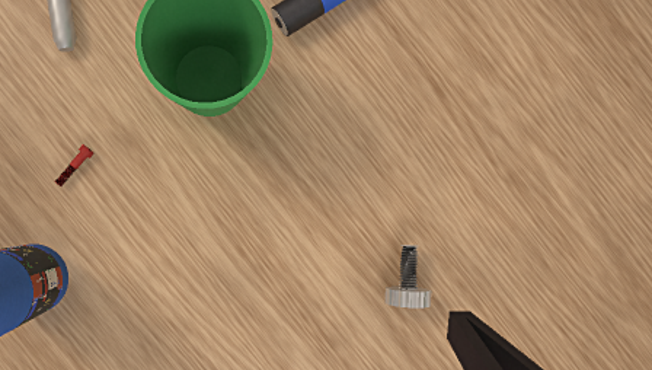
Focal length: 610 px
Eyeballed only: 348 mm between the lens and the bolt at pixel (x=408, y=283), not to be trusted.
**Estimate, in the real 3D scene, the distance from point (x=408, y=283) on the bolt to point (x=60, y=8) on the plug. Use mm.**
Estimated: 280 mm.

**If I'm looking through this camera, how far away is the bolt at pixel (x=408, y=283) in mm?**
Estimated at 395 mm.

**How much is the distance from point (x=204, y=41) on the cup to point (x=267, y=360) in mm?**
Roughly 211 mm.

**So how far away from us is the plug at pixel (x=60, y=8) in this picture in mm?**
370 mm, roughly.

